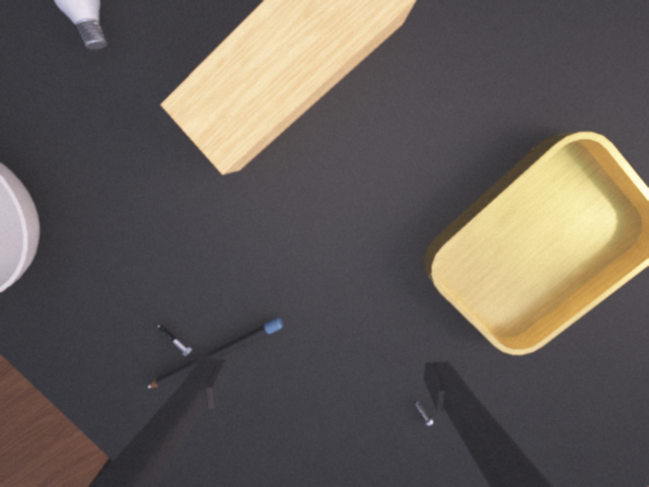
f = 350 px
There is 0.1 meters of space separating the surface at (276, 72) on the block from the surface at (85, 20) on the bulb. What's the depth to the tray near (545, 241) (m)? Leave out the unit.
0.21

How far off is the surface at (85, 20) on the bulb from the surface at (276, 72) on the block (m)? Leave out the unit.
0.1

